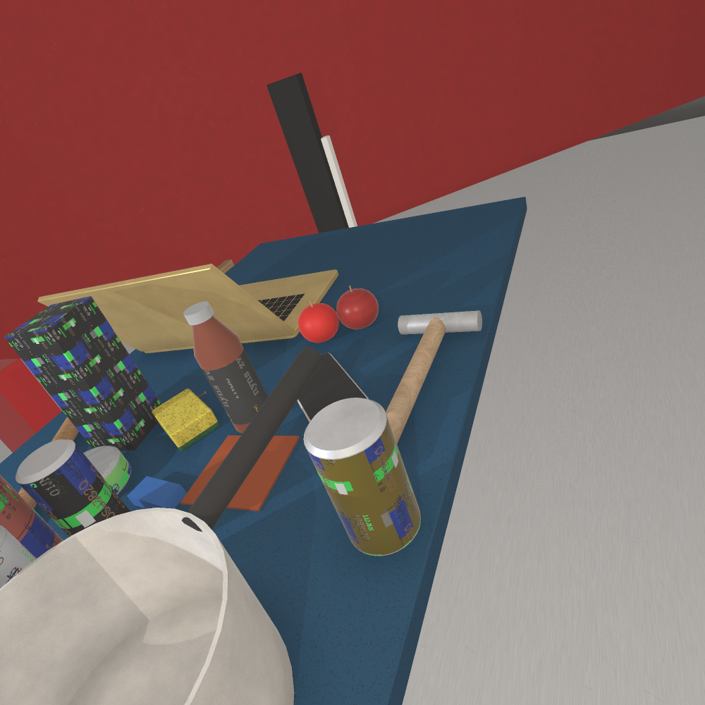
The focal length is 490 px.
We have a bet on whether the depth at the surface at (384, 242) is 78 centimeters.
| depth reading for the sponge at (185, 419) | 62 centimeters |
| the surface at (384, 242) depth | 103 centimeters |
